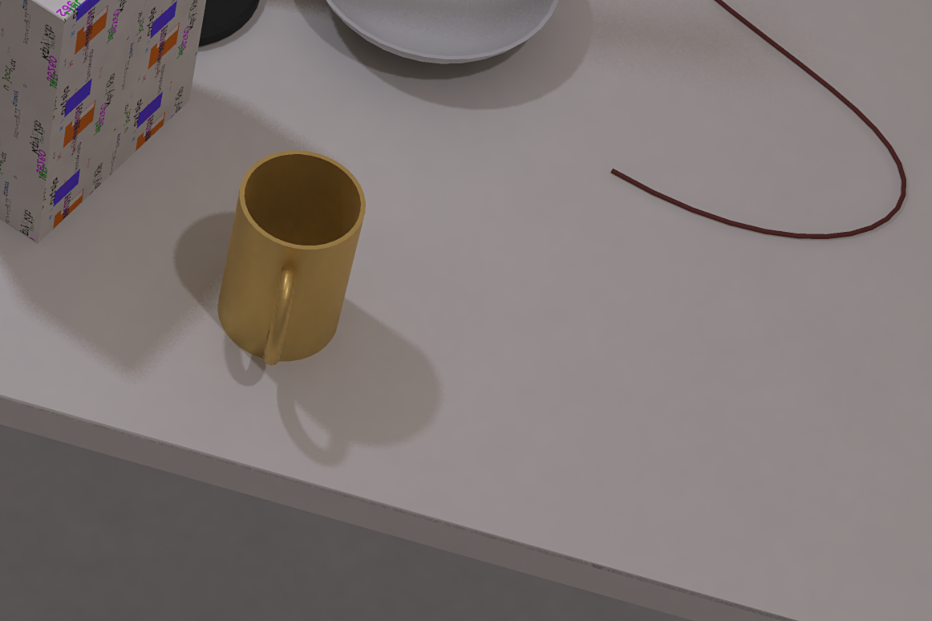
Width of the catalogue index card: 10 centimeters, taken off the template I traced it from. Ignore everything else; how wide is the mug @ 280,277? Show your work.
Depth: about 200.9 cm
Edge pixels: (229, 243), (349, 272)
Apparent span = sqrt((349 - 229)^2 + (272 - 243)^2) = 123 px
Focal length: about 3270 px
Physical span = depth * apparent span / focal length = 200.9 * 123 / 3270 = 7.6 cm
